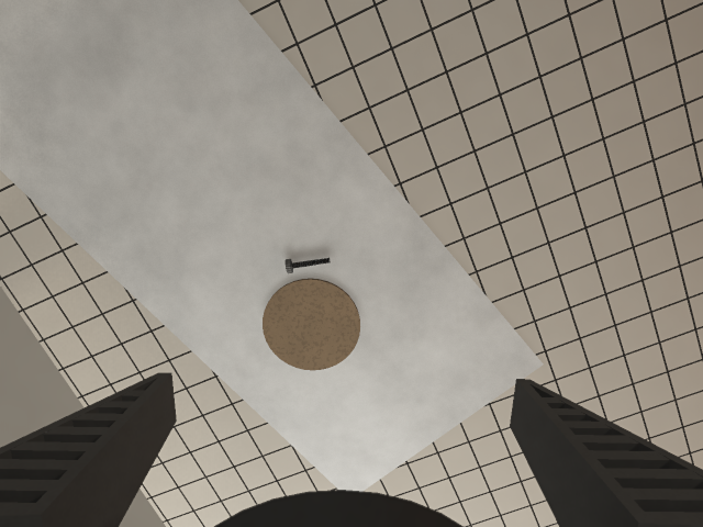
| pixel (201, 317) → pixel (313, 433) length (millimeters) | 178 |
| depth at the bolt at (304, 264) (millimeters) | 421 |
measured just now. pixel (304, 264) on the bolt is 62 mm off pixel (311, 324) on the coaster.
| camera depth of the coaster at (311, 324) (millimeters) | 415 |
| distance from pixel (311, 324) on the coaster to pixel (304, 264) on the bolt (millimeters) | 62 |
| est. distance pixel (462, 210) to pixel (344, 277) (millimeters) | 124 |
